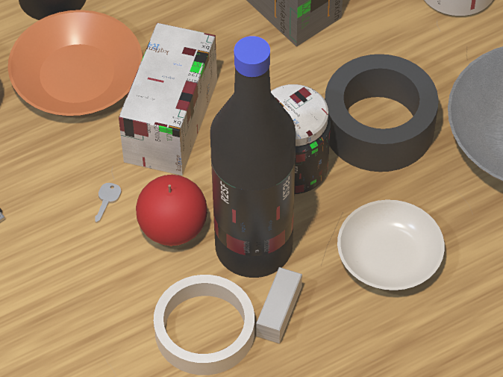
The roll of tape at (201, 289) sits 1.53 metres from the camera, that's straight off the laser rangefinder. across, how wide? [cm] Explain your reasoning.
Depth ≈ 153.0 cm (from the question)
Opposite edges: (154, 325), (254, 325)
Size in pixels = 254 - 154 = 100 px
Focal length ≈ 1640 px
Real size = depth * size in pixels / focal length = 153.0 * 100 / 1640 = 9.3 cm
